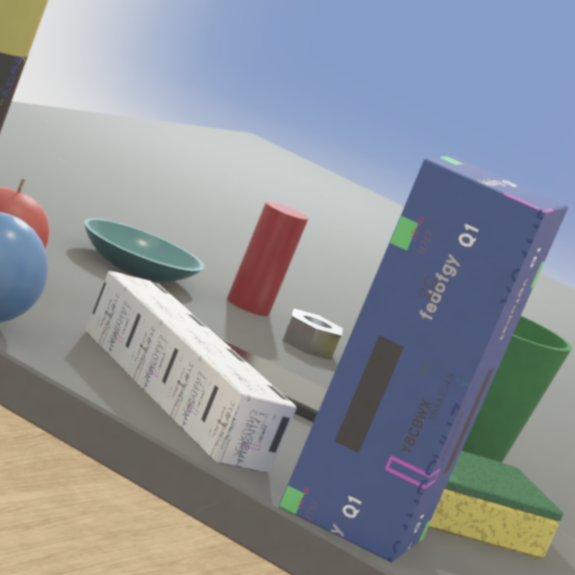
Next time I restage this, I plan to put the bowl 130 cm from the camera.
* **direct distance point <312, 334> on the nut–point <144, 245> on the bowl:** 17 cm
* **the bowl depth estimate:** 163 cm
